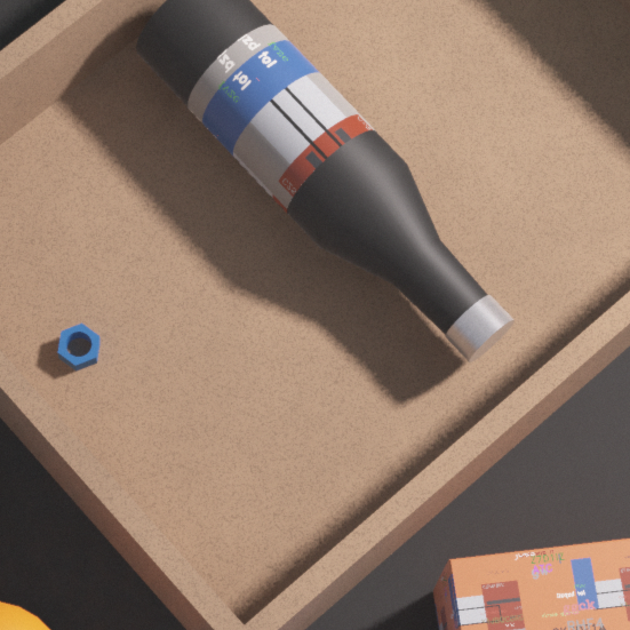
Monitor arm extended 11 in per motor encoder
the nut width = 0.8 in
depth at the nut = 45.5 in
